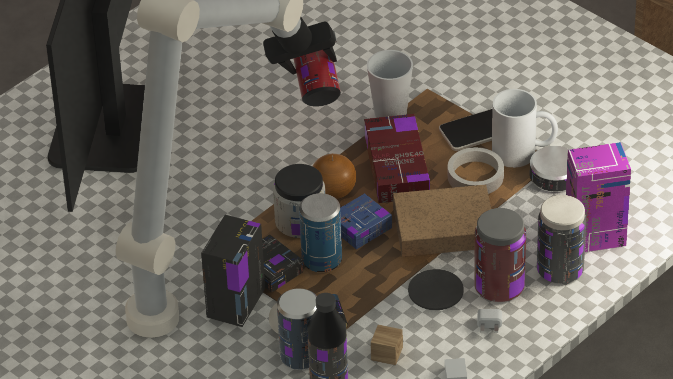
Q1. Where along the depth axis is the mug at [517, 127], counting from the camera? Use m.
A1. 4.51 m

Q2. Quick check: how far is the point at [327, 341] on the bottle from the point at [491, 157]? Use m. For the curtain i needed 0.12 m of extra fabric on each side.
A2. 0.6 m

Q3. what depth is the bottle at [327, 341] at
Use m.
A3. 4.11 m

